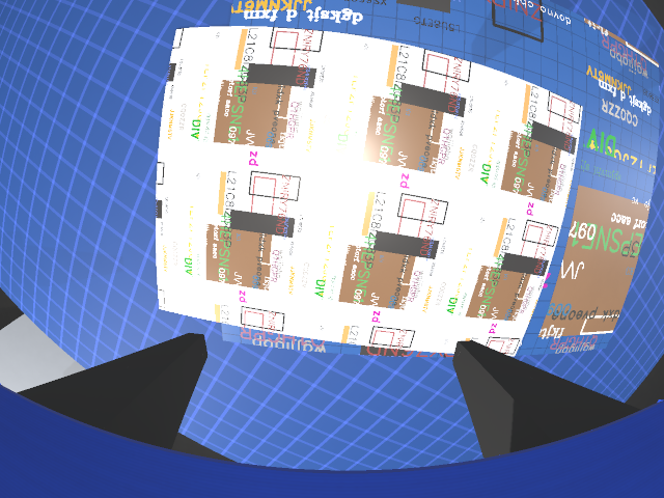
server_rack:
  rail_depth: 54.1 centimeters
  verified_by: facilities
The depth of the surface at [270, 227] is 20.7 centimeters.
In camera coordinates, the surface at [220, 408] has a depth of 25.9 centimeters.
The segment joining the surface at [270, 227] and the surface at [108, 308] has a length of 17.1 centimeters.
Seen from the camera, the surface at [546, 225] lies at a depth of 20.1 centimeters.
